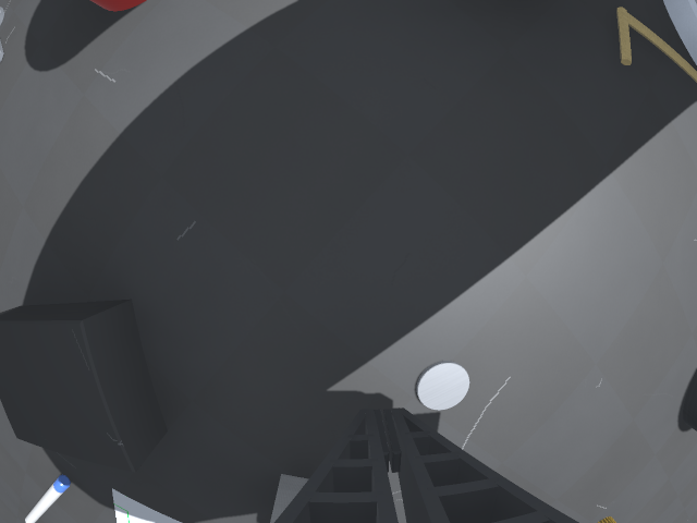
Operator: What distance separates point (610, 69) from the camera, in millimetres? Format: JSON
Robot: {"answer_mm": 91}
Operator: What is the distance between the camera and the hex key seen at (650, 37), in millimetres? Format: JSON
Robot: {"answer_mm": 85}
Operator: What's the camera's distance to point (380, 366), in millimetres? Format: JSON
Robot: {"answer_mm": 103}
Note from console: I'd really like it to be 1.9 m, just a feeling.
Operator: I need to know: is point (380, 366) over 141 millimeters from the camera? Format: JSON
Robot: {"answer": false}
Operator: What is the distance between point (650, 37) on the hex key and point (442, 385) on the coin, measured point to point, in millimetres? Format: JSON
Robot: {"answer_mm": 179}
